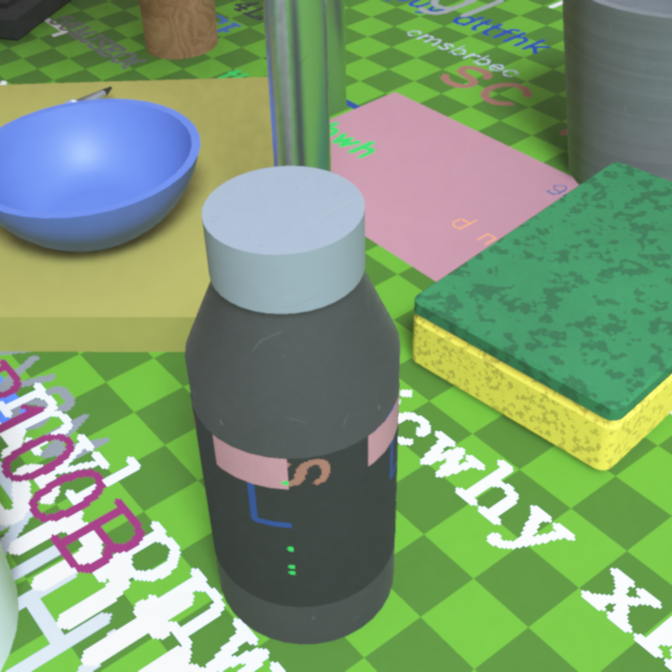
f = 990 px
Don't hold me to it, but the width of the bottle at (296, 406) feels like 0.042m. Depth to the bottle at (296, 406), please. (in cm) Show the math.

Real size ≈ 4.2 cm
Edges: (191, 403), (398, 407)
Apparent size = √((398 - 191)² + (407 - 403)²) = 207 px
Distance from the camera = focal length × real size / apparent size = 990 × 4.2 / 207 = 20.1 cm
